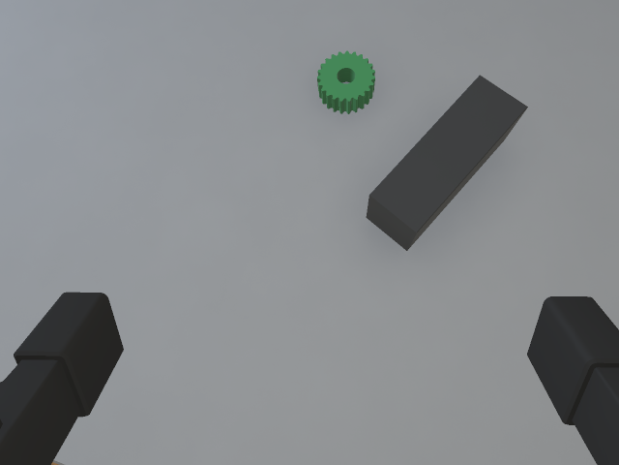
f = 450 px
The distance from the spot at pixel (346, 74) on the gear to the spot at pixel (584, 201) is 18.2 cm.
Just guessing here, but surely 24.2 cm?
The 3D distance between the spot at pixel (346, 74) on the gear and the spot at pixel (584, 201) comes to 18.2 cm.
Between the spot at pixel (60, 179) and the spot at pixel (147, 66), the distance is 10.9 cm.
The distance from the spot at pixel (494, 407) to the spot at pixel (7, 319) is 31.7 cm.
